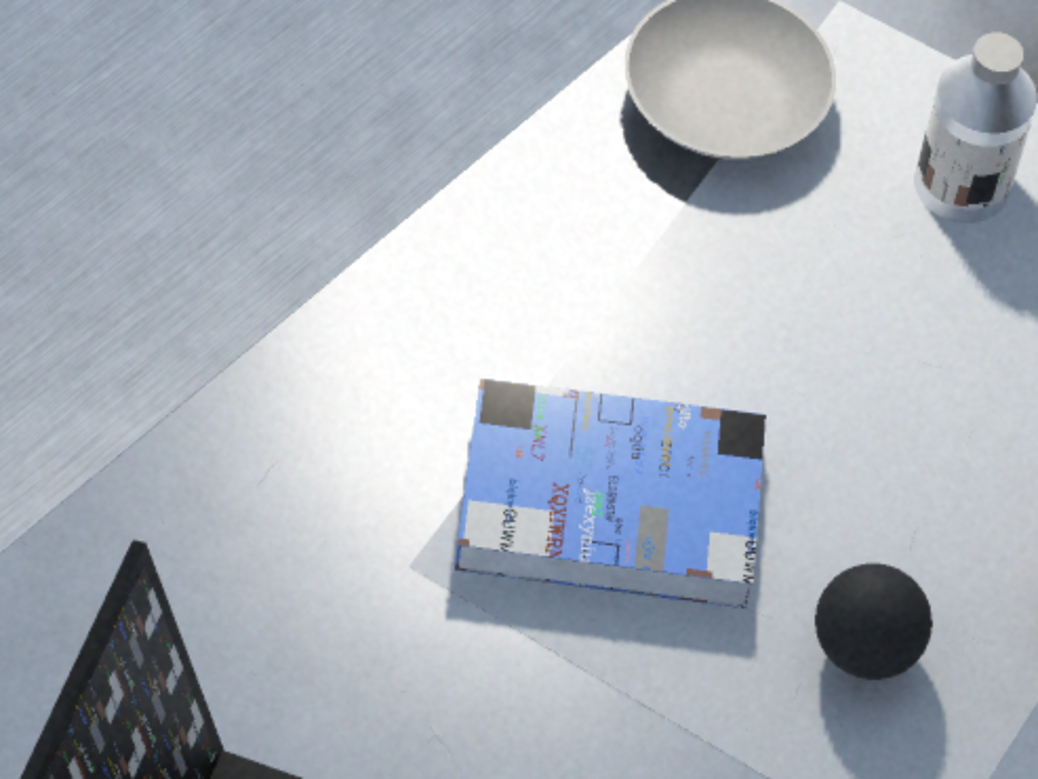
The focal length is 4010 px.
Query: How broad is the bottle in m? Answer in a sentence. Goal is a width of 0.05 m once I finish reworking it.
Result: I'd put it at 0.06 m.
